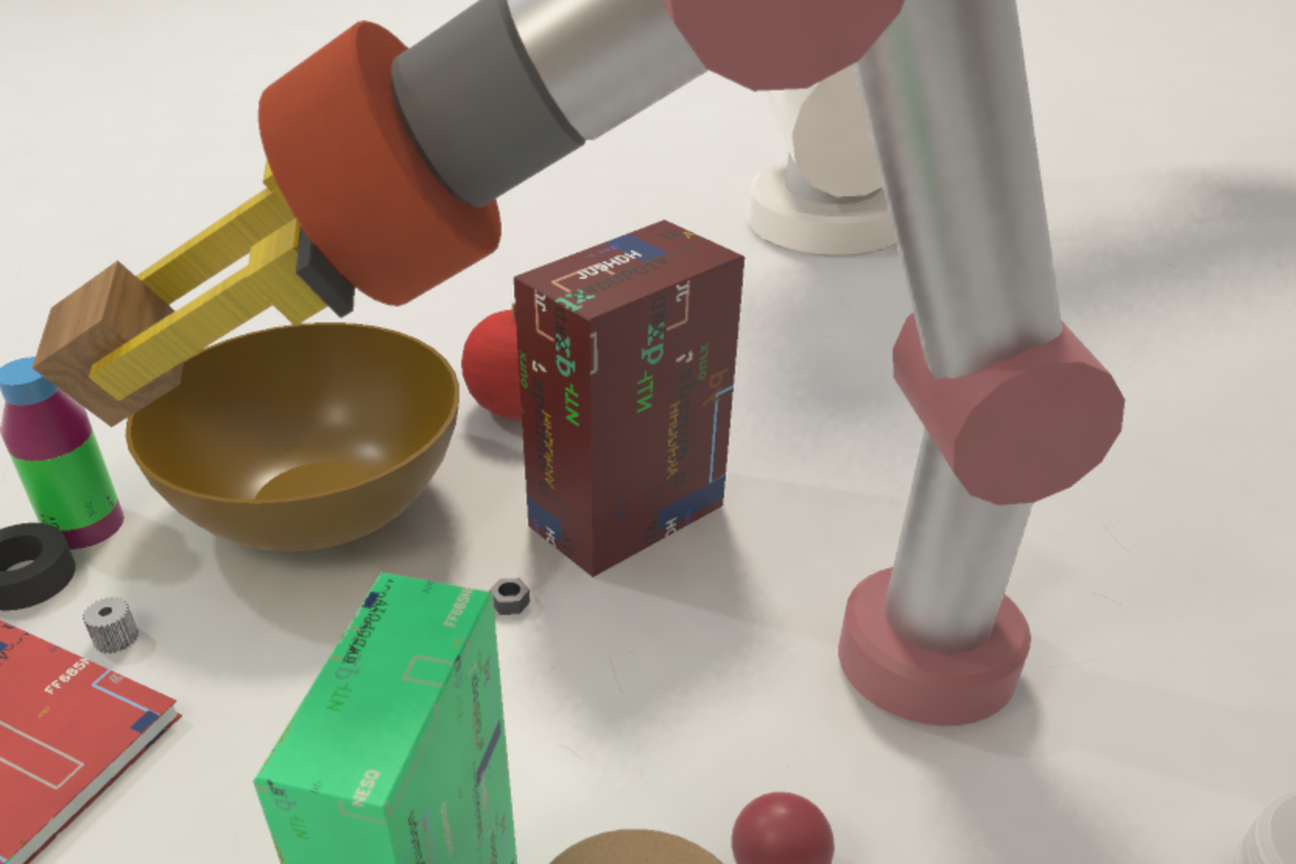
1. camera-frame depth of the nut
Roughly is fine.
62 cm
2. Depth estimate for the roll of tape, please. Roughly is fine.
65 cm
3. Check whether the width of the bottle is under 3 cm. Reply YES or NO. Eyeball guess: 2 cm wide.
NO
